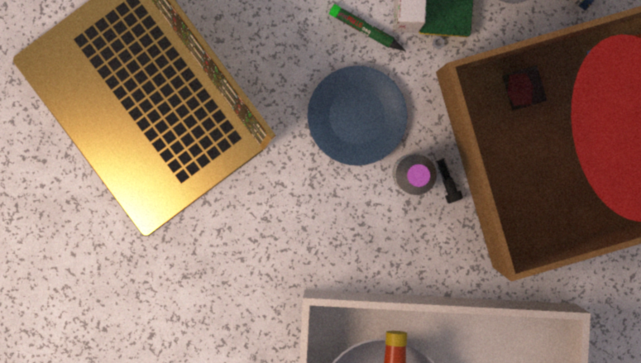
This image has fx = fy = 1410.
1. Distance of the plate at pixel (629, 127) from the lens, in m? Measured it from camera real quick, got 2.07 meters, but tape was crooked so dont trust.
1.86
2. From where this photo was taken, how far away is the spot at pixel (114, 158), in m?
2.06
